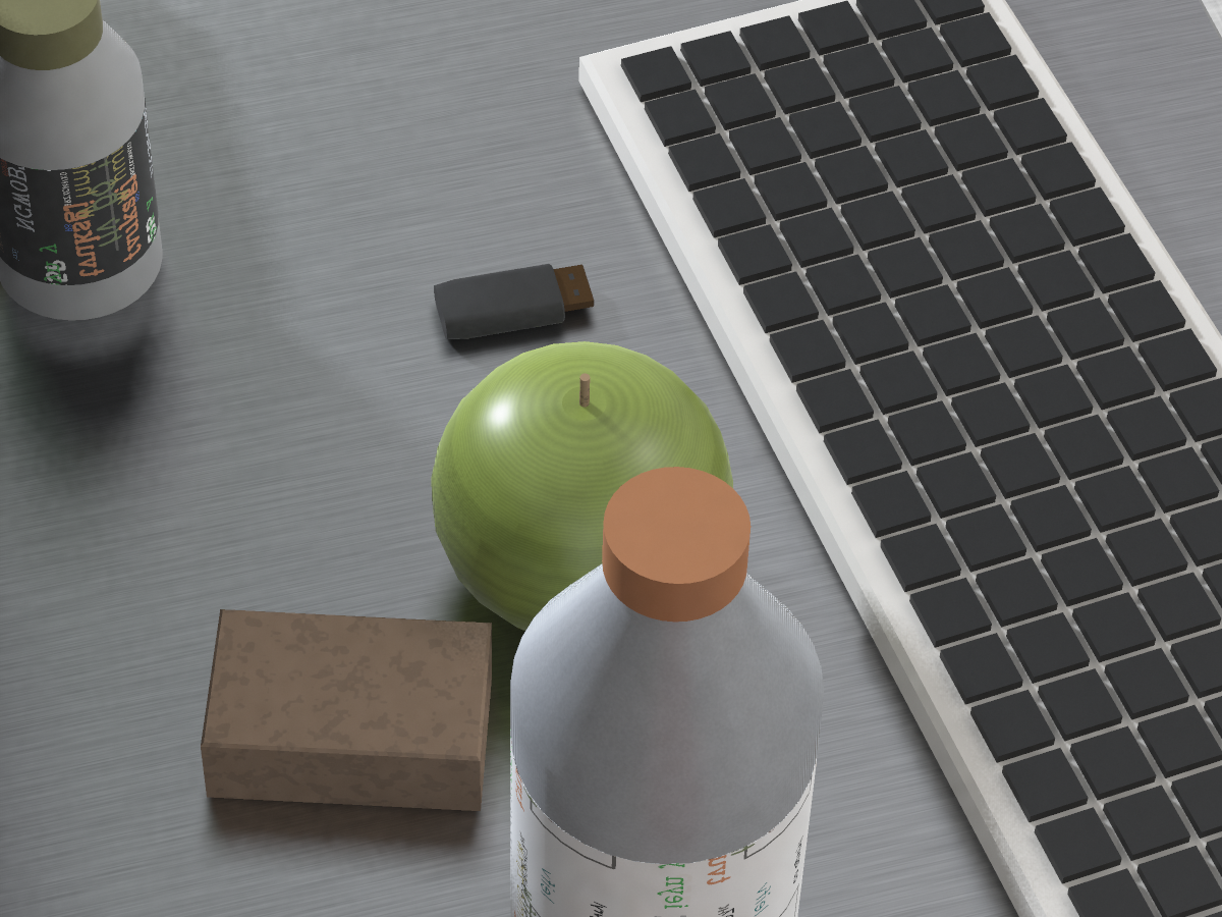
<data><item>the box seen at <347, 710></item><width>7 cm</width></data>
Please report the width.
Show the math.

Physical size = 7.0 cm (given)
There's nothing to calculate: the width is 7.0 cm.
